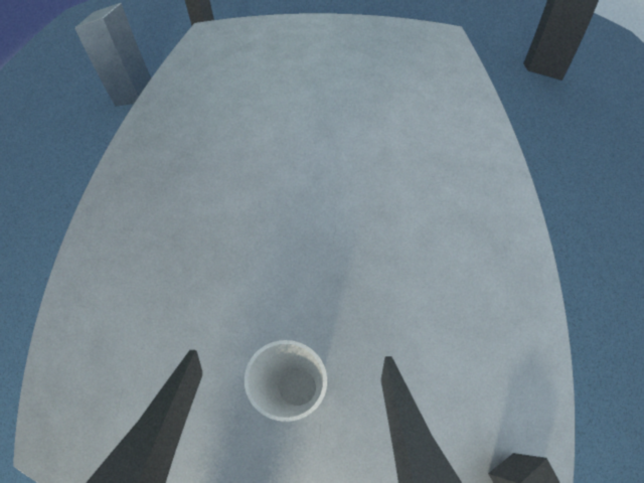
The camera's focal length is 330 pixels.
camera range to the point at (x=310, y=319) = 36.9 cm.
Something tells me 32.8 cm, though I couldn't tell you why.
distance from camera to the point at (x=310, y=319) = 36.9 cm.
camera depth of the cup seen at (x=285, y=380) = 33.2 cm.
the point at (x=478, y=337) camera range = 35 cm.
